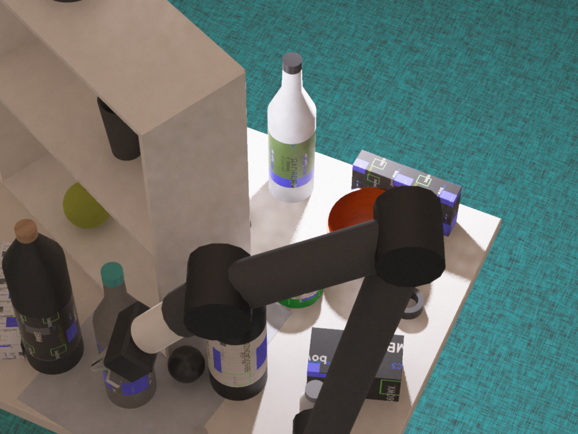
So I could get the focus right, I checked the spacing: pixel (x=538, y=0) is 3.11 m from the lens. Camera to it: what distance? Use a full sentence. The scene depth at pixel (x=538, y=0) is 3.11 m.
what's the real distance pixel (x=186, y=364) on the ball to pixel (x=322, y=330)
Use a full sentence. The 3D distance between pixel (x=186, y=364) on the ball and pixel (x=322, y=330) comes to 0.17 m.
